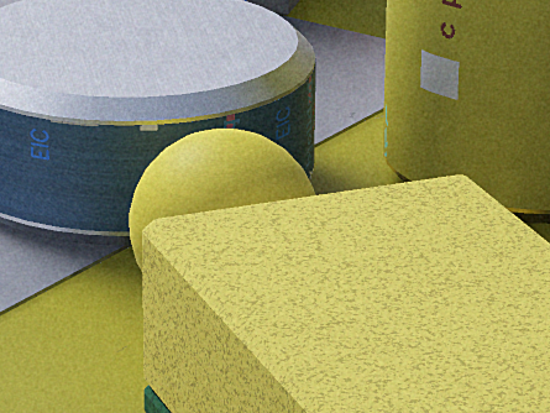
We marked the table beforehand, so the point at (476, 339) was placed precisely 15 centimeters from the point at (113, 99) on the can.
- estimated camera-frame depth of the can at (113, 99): 61.2 centimeters.
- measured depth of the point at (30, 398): 55.7 centimeters.
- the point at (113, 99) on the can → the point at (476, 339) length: 15 centimeters.
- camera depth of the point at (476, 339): 48.8 centimeters.
